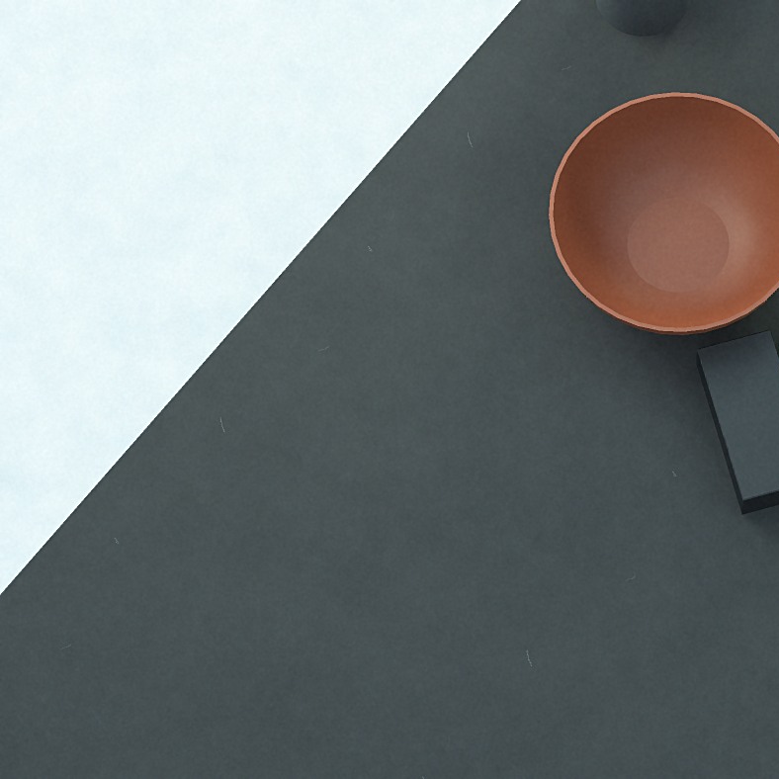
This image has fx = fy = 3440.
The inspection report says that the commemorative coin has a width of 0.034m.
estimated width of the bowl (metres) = 0.2
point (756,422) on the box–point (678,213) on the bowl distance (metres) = 0.2
